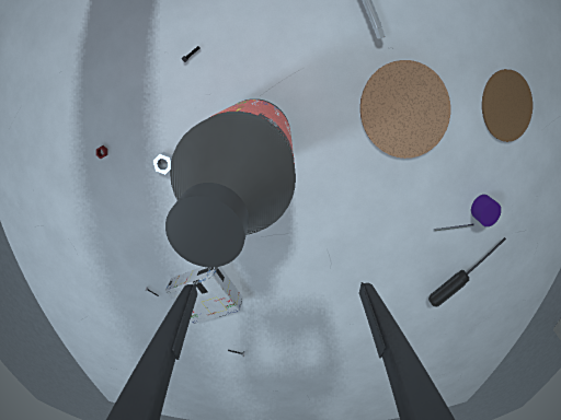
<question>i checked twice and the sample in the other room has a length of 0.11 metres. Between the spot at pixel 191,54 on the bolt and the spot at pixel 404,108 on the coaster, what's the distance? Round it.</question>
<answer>0.21 metres</answer>
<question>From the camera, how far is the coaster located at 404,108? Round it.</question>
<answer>0.25 metres</answer>
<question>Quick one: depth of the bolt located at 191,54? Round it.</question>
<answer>0.23 metres</answer>
